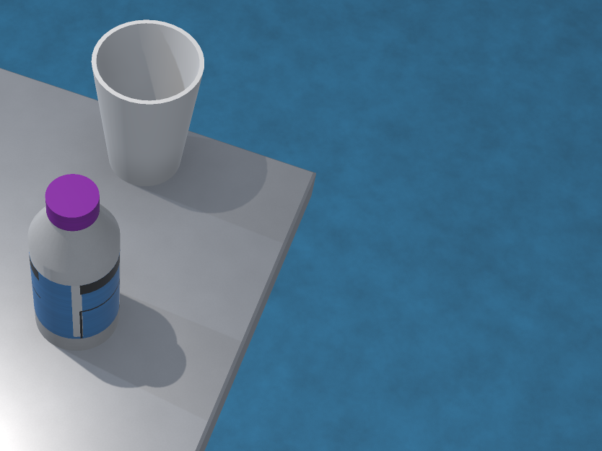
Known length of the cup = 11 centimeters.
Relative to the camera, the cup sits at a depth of 86.5 centimeters.
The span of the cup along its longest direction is 11 centimeters.
